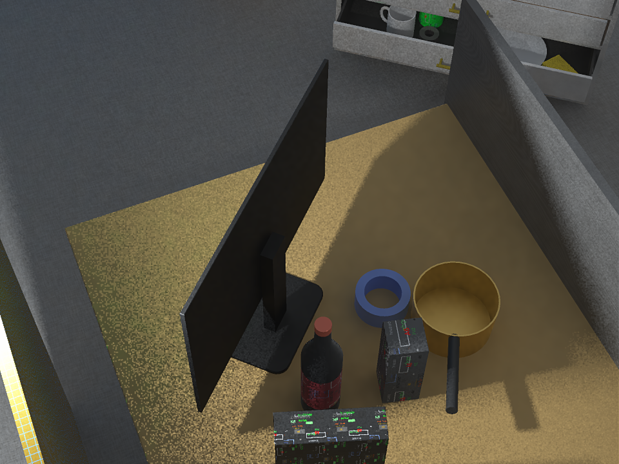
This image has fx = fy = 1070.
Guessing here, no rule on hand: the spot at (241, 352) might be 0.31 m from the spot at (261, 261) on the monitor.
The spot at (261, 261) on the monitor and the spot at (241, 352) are 0.26 m apart.
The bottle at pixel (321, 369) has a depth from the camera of 1.89 m.
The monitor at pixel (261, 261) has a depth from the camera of 1.94 m.
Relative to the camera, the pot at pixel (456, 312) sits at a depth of 2.18 m.
